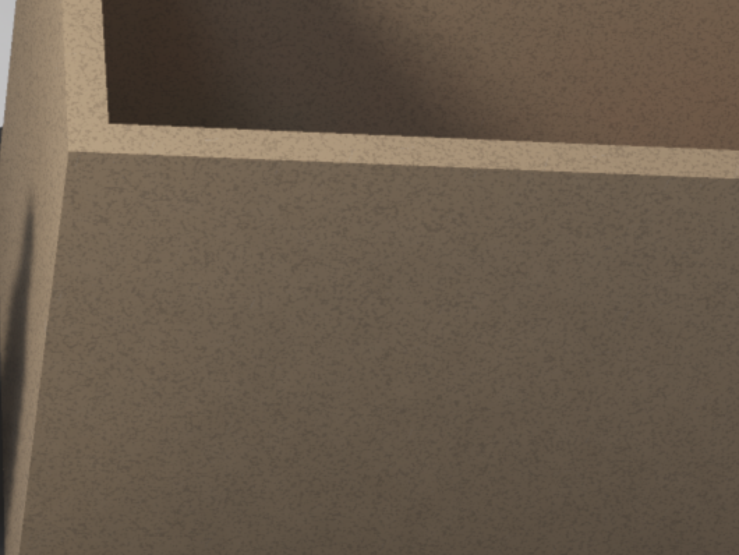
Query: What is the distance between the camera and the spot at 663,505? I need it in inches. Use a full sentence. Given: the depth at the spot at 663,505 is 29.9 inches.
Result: Seen from the camera, the spot at 663,505 lies at a depth of 29.9 inches.
